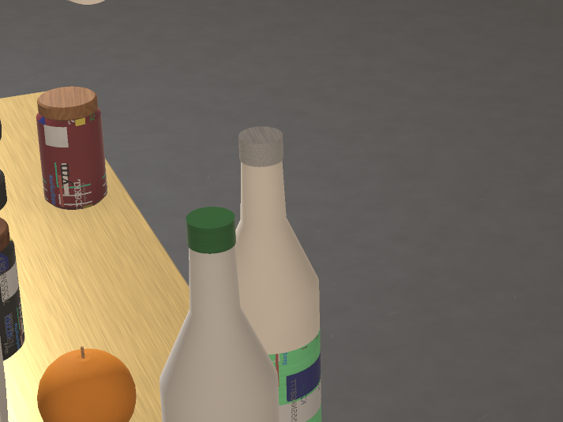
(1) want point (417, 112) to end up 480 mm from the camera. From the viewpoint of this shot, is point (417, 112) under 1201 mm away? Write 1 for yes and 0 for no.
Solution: 0
